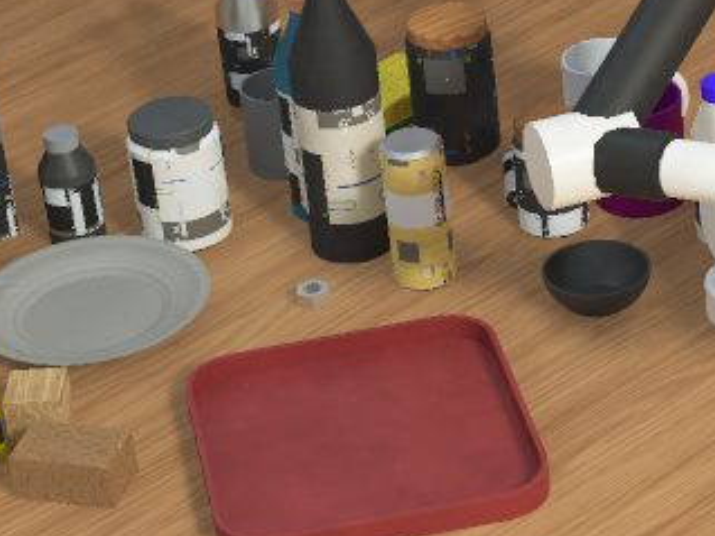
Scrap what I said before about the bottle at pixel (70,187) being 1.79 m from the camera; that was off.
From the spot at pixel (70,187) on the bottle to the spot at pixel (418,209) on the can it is 0.33 m.
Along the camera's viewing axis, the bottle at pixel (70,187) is 2.4 m out.
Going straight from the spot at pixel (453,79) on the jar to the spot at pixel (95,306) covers 0.38 m.
